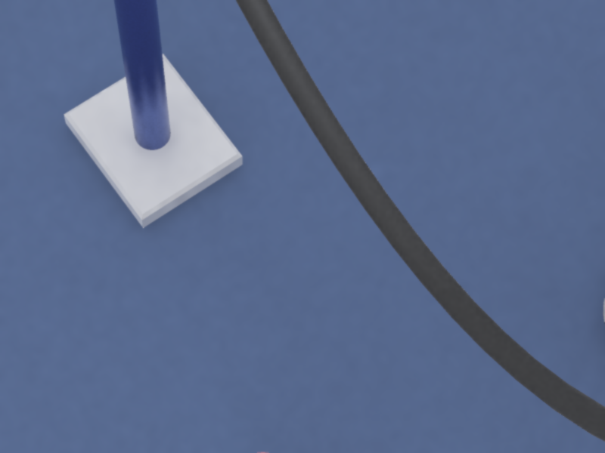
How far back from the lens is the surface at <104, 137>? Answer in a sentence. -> The camera depth at the surface at <104, 137> is 96.2 cm.
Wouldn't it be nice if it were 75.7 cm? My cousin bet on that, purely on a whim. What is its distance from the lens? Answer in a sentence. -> The distance from the camera to the surface at <104, 137> is 96.2 cm.
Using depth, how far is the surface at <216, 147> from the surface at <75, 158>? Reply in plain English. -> Straight-line distance, the surface at <216, 147> to the surface at <75, 158>: 8 cm.
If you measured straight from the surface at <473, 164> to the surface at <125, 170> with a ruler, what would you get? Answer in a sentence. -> Going straight from the surface at <473, 164> to the surface at <125, 170> covers 19.3 cm.
